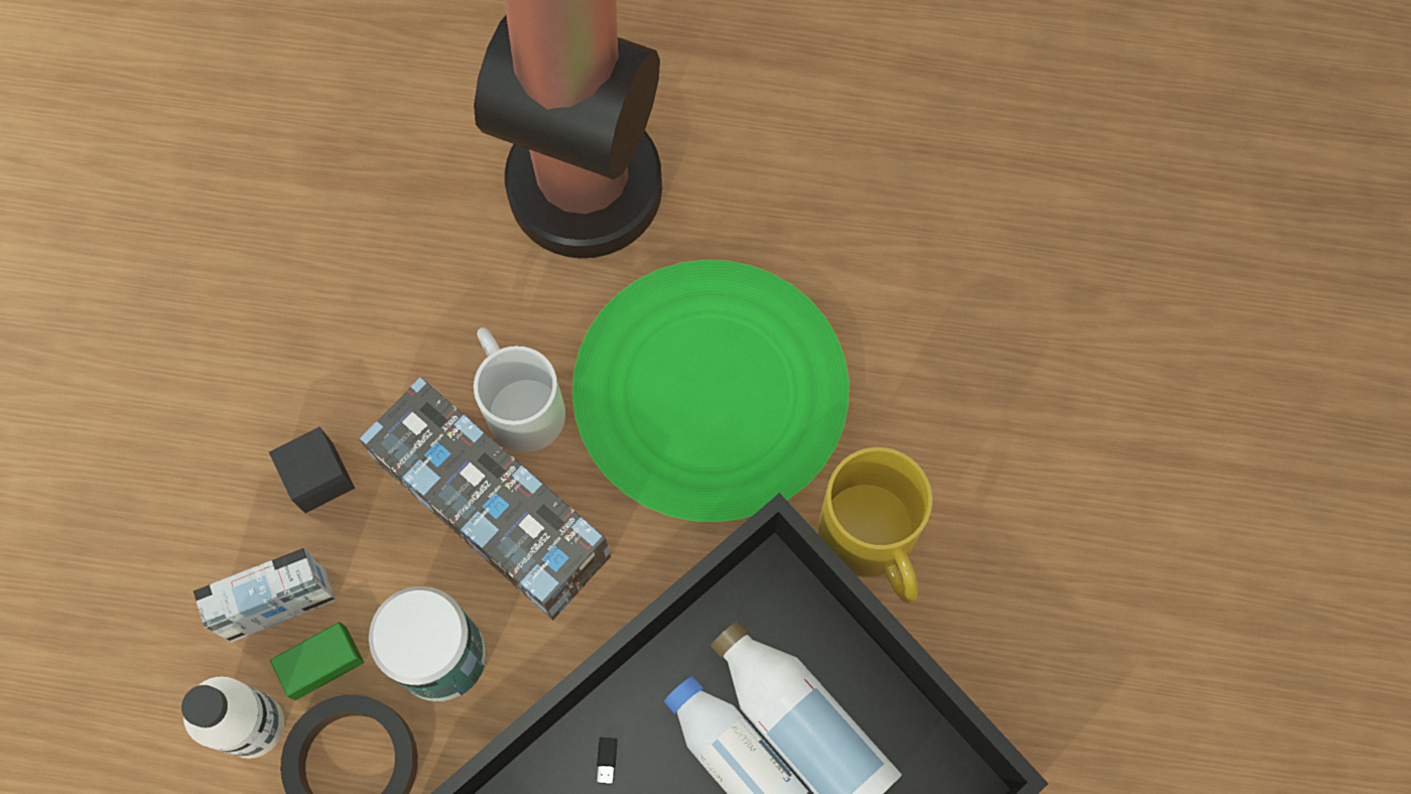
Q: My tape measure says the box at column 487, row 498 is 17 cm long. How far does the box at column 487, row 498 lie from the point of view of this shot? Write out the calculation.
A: Physical span ≈ 17.0 cm, as given
Edge pixels: (389, 409), (585, 584)
Span in pixels = sqrt((585 - 389)^2 + (584 - 409)^2) = 263 px
Focal length ≈ 1530 px
Distance from the camera = focal length * physical span / span in pixels = 1530 * 17.0 / 263 = 98.9 cm
